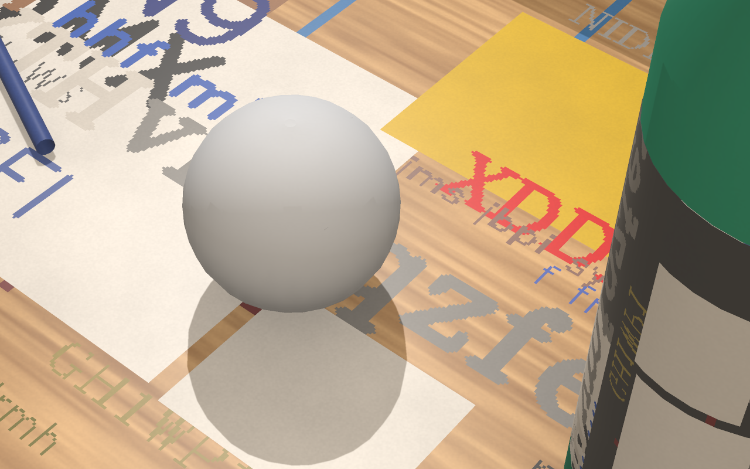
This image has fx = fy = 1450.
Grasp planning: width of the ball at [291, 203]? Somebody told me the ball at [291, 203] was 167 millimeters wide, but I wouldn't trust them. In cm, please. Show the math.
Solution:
Depth ≈ 33.9 cm
Opposite edges: (182, 204), (400, 204)
Apparent span = 400 − 182 = 218 px
Actual span = depth × apparent span ÷ focal length = 33.9 × 218 ÷ 1450 = 5.1 cm
